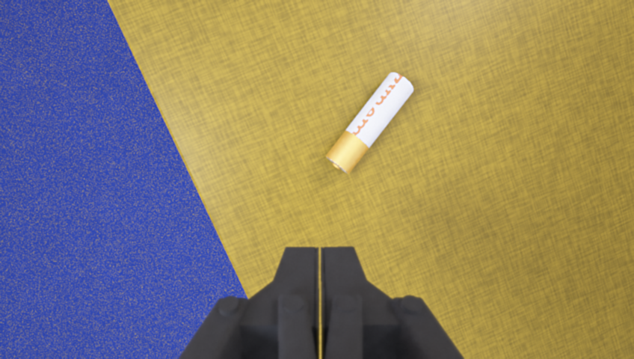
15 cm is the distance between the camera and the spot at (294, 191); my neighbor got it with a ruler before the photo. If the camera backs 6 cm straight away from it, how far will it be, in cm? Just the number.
21
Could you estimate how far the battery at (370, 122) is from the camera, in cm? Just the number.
14
